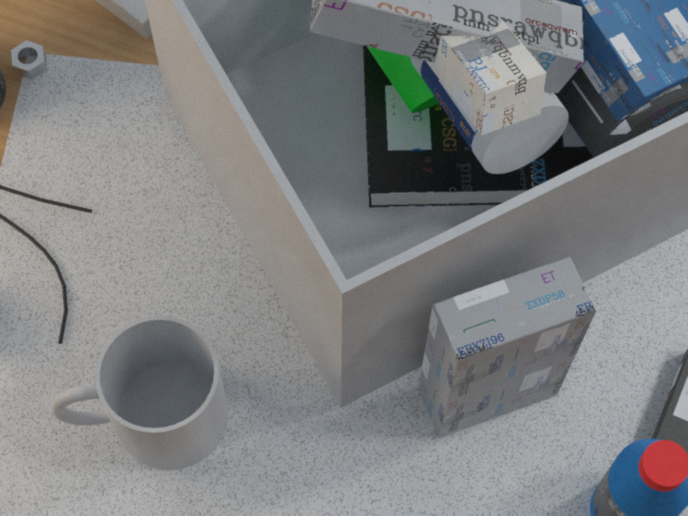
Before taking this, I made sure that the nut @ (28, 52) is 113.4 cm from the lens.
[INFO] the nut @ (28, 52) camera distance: 113.4 cm
